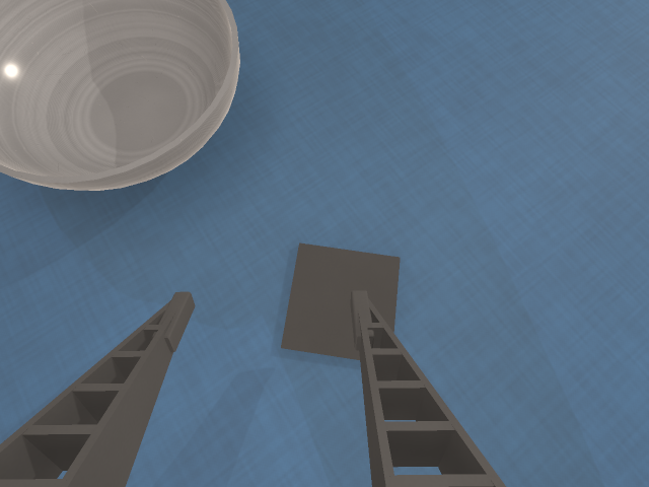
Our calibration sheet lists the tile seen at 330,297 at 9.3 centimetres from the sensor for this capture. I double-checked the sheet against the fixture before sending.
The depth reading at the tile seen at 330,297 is 9.3 centimetres.
